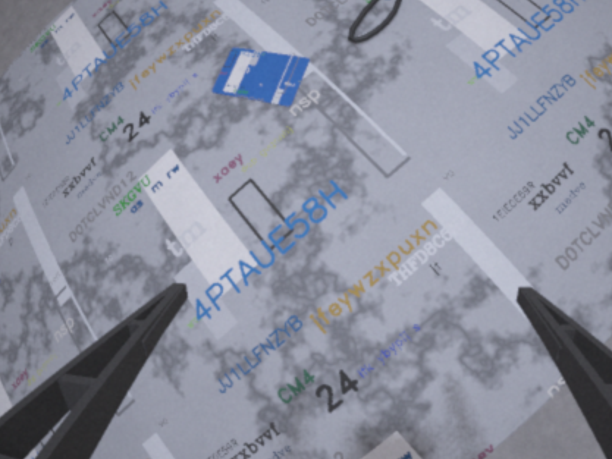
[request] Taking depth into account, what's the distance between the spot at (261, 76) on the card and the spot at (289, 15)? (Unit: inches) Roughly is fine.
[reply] 3 inches
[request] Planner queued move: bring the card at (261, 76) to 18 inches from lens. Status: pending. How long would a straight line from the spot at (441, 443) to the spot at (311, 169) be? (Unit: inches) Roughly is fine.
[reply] 10 inches
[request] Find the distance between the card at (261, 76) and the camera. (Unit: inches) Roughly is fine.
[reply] 17 inches
